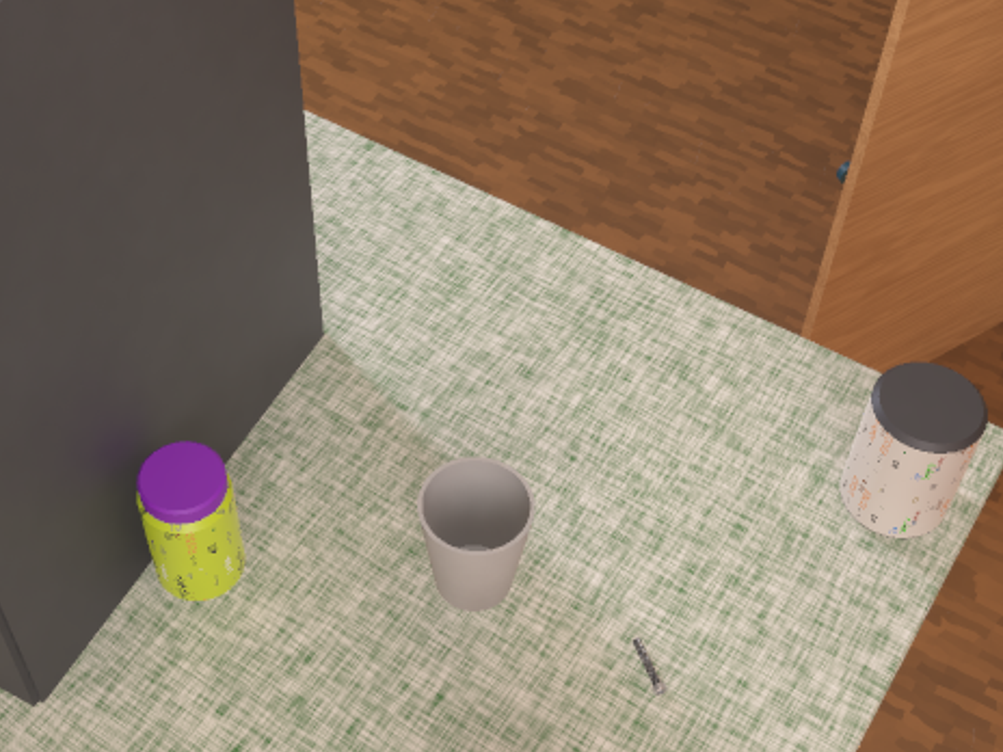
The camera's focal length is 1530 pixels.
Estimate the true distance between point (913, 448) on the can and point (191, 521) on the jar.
46cm

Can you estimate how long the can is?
12.5cm

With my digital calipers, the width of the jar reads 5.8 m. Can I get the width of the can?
7cm

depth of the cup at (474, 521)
103.8cm

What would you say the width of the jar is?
Roughly 5.8cm. The 5.8 m figure must have the wrong number or unit.

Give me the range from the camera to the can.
97.8cm

